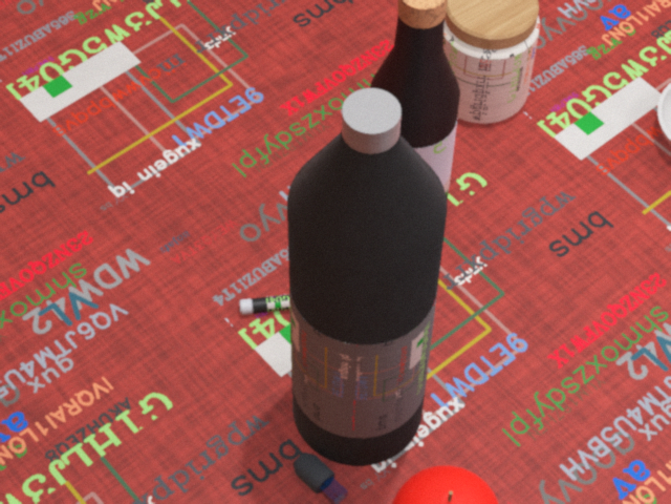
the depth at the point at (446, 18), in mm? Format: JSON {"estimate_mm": 1088}
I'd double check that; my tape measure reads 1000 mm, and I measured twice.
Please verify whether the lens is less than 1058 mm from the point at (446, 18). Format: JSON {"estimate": true}
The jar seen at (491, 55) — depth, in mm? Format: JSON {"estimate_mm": 993}
